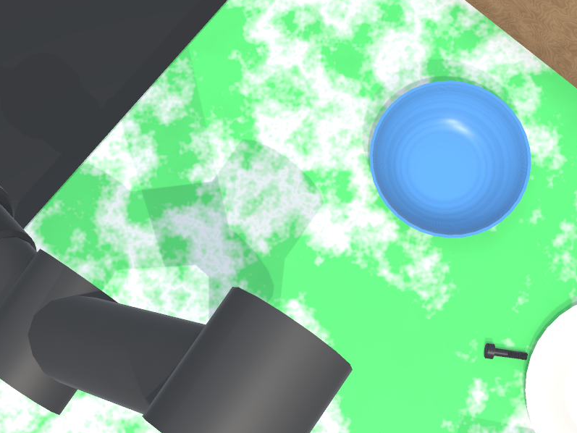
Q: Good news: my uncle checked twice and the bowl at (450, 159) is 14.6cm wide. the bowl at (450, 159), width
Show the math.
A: Actual span = 14.6 cm, as given
There's nothing to calculate: the width is 14.6 cm.
